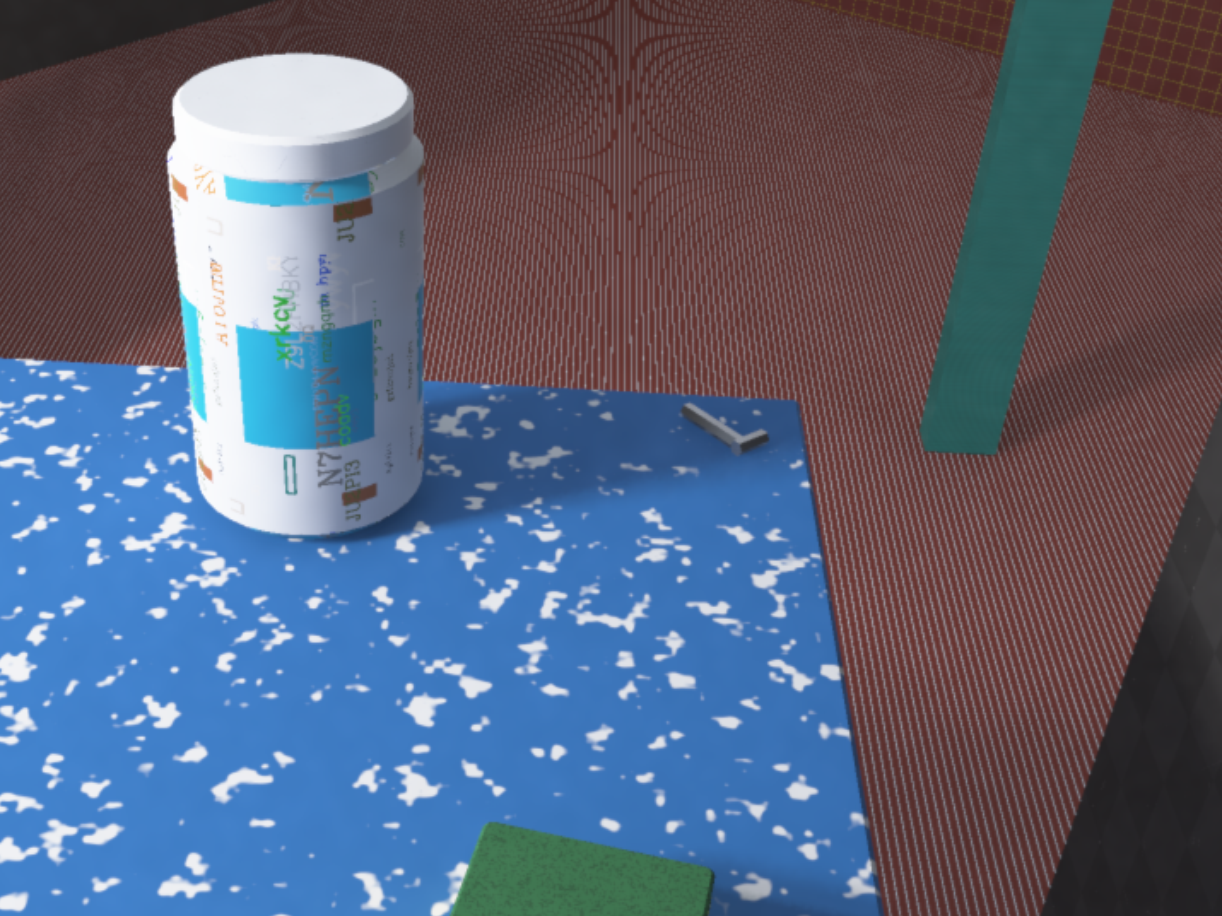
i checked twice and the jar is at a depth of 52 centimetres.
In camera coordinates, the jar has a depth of 52 centimetres.
